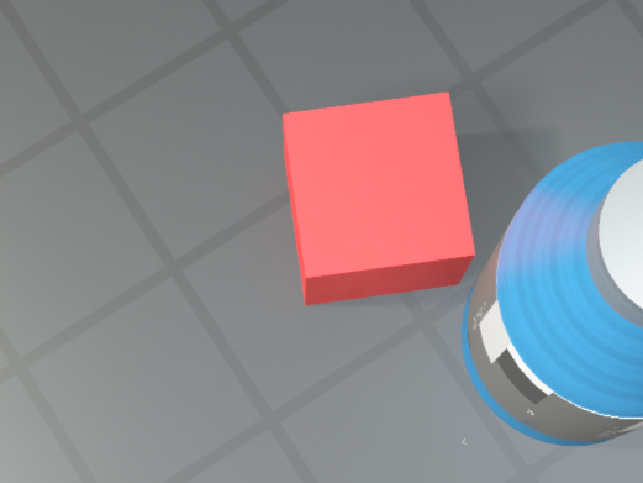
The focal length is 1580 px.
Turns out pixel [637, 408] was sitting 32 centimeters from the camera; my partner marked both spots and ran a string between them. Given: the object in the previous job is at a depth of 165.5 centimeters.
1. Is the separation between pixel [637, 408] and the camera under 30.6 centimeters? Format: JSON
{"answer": false}
